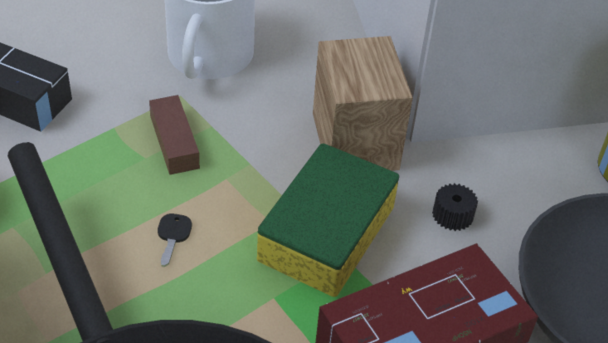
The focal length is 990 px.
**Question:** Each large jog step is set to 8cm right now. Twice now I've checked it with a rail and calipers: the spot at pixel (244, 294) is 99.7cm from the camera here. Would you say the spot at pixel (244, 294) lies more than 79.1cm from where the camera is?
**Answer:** Yes

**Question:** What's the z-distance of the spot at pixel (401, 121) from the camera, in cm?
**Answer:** The camera is 107cm from the spot at pixel (401, 121).

